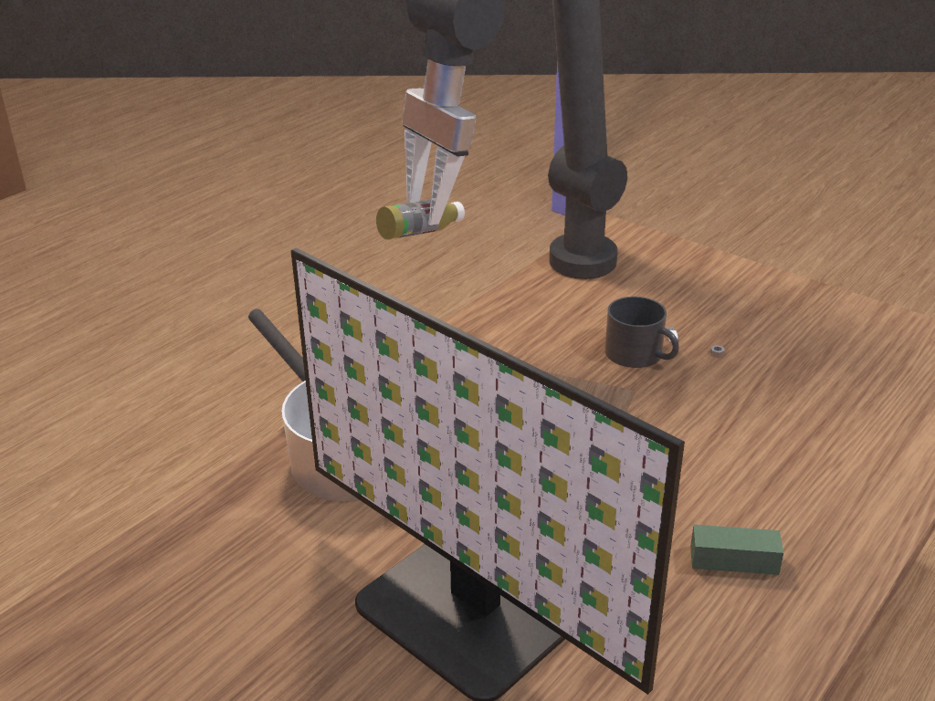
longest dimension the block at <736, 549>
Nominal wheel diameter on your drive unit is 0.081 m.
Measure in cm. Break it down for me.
Depth ≈ 127.6 cm
Opposite edges: (690, 546), (782, 553)
Size in the image = √((782 - 690)² + (553 - 546)²) = 92 px
Focal length ≈ 1080 px
Real size = depth × size in the image / focal length = 127.6 × 92 / 1080 = 10.9 cm
